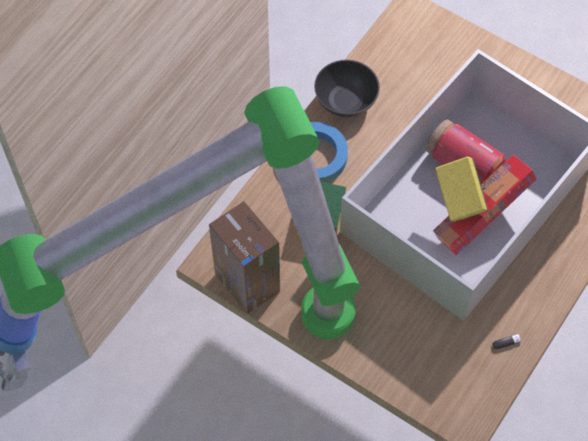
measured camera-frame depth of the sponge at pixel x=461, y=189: 7ft.
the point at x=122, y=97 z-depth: 8ft.
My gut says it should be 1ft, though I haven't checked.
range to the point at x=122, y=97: 8ft.
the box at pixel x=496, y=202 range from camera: 7ft.
